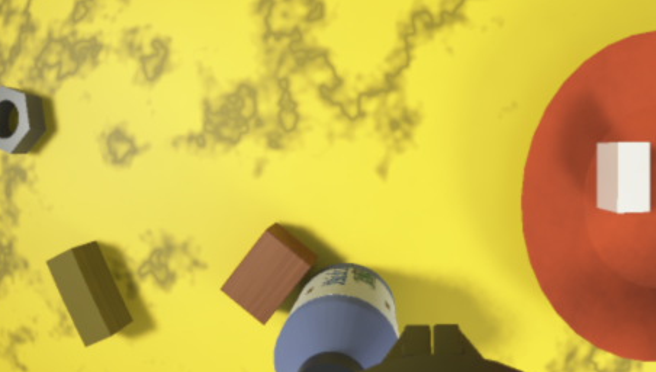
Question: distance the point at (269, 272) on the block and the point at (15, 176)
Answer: Approximately 7.7 inches

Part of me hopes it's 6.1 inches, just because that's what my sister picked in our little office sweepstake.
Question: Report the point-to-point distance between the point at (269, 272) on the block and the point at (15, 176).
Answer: Approximately 7.7 inches

